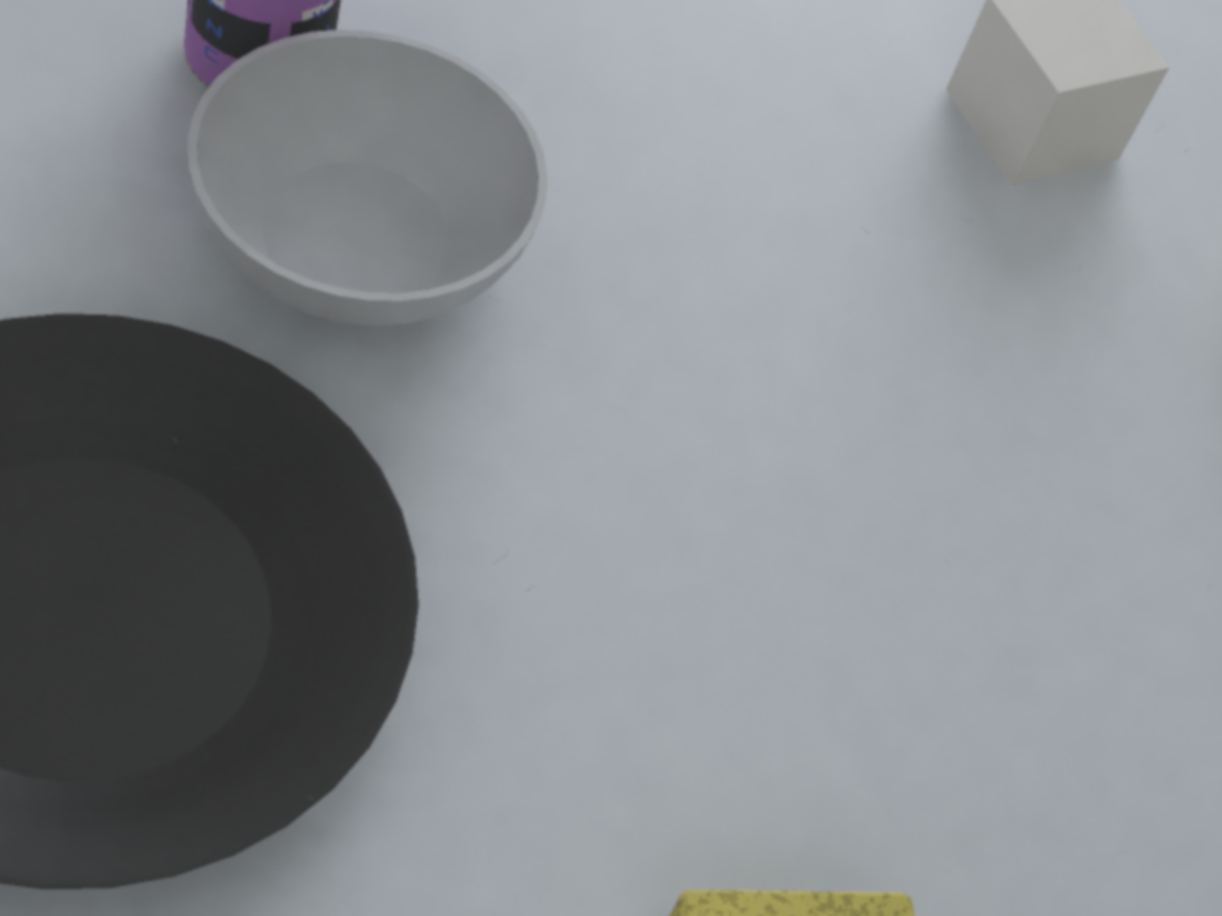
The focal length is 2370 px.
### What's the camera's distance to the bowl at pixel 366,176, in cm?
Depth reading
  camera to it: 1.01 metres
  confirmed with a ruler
101 cm

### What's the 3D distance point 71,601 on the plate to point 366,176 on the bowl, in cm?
roughly 24.2 cm

